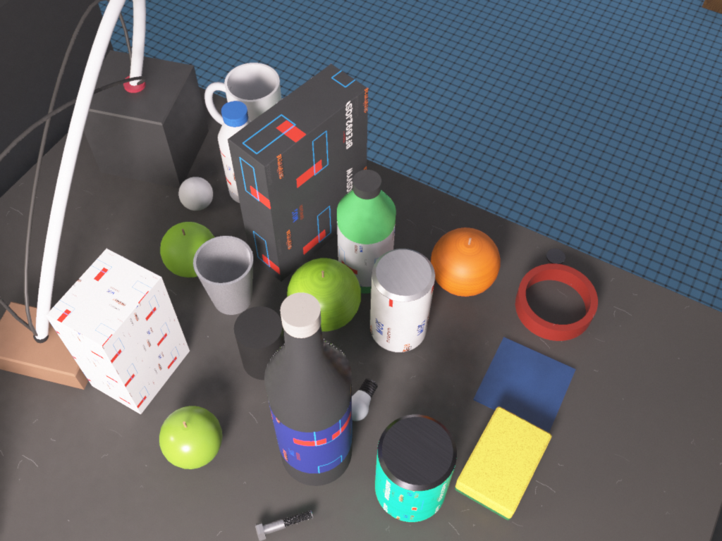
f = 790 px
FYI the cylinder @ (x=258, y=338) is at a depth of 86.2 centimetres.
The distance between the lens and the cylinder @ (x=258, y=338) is 86.2 centimetres.
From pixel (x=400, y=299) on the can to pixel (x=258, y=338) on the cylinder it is 16.2 centimetres.
